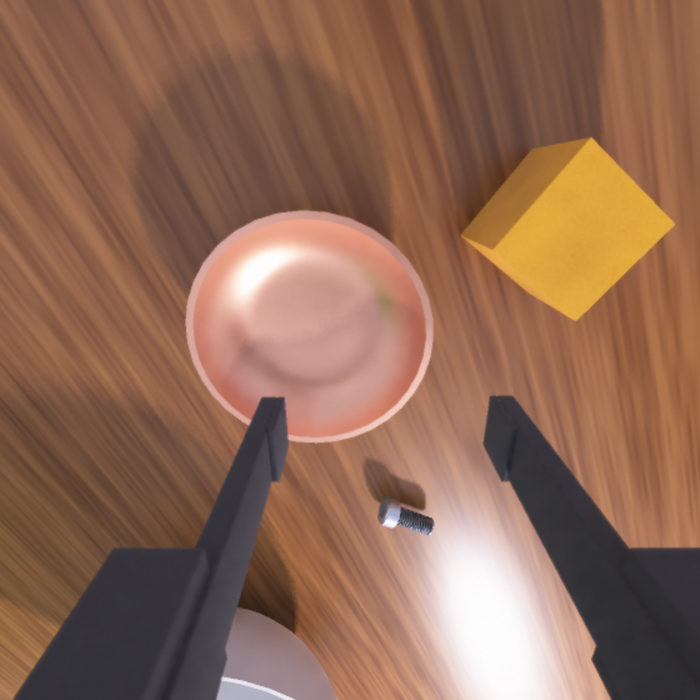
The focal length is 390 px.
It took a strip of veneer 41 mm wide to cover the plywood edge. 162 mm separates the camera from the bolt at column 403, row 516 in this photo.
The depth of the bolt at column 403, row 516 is 162 mm.
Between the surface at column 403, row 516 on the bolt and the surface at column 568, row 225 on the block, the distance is 123 mm.
